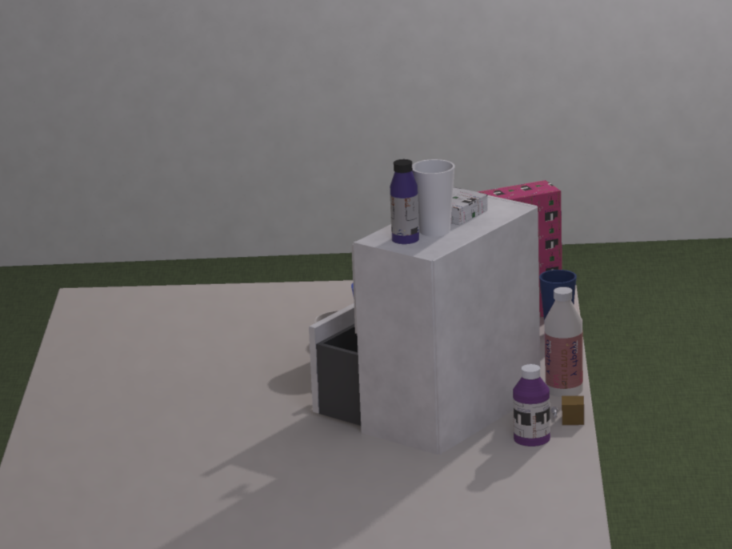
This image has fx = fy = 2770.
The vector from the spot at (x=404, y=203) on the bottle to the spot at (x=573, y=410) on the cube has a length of 0.46 meters.
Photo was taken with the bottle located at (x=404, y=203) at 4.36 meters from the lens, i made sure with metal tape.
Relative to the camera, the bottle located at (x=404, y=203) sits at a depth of 4.36 meters.
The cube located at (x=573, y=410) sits 4.51 meters from the camera.
